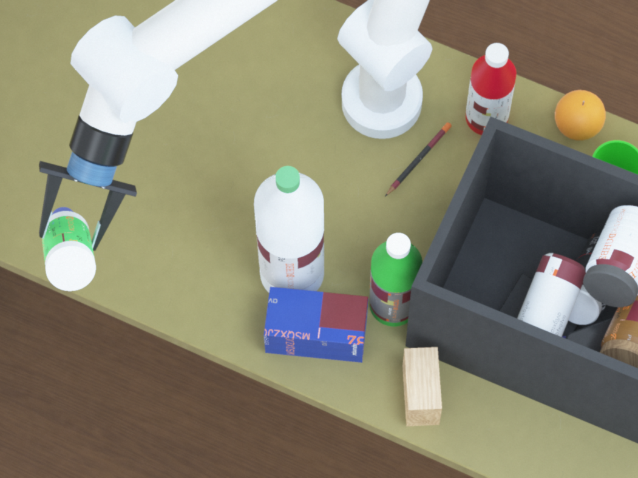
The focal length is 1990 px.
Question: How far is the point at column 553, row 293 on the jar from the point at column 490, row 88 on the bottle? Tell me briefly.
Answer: That's roughly 31 cm.

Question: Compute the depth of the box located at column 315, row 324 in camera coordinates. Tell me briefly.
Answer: I'd estimate 262 cm.

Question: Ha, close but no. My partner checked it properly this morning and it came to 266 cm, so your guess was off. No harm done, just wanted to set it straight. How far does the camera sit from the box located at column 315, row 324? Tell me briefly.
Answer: The camera is 266 cm from the box located at column 315, row 324.

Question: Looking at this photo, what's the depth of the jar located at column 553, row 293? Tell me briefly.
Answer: That's 258 cm.

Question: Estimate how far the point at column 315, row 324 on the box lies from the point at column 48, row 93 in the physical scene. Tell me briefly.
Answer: Straight line: 55 cm.

